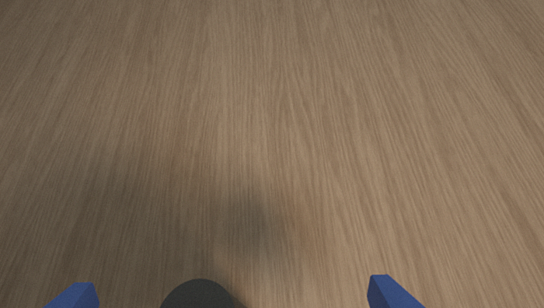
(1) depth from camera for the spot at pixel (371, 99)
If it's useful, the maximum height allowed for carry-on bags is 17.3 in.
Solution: 9.8 in
